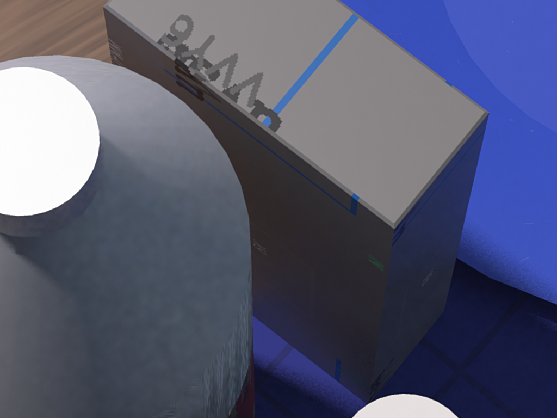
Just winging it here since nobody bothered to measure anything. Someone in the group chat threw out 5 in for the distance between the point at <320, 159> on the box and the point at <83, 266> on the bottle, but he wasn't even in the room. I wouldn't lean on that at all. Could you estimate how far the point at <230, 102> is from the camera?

~28 in.

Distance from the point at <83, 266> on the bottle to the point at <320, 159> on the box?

~4 in.

